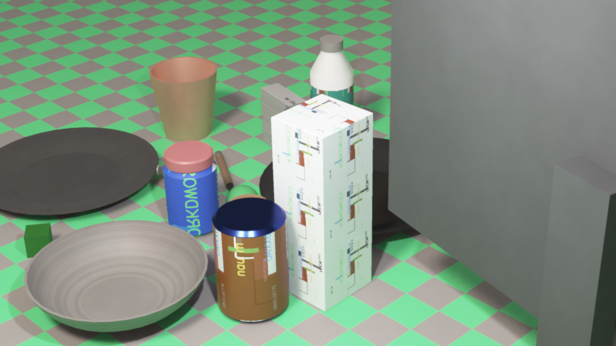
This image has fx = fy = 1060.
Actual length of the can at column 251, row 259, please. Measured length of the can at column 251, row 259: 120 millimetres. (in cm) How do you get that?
True size: about 12.0 cm, as given
So the length is 12.0 cm.
